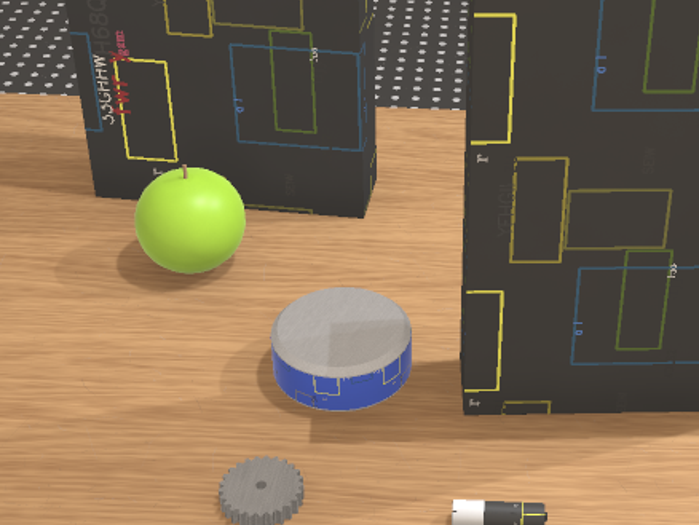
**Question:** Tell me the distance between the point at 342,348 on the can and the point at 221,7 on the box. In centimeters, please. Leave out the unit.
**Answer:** 25.2

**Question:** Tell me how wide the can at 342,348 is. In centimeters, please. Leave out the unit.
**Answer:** 8.2

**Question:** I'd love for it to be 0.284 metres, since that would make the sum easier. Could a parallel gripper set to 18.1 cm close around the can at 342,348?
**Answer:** Yep

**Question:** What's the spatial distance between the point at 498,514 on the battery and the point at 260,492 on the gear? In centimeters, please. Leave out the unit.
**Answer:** 13

